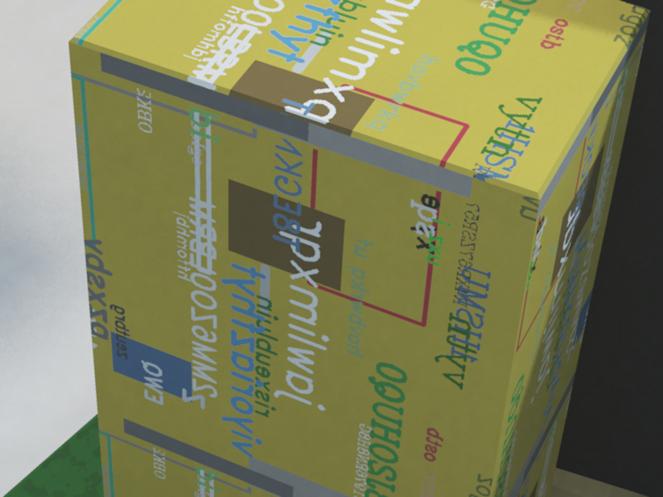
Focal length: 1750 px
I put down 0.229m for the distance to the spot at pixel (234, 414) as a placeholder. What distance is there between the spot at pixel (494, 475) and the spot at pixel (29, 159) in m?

1.428

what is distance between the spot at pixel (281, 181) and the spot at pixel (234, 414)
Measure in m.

0.072

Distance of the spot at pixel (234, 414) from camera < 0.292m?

no

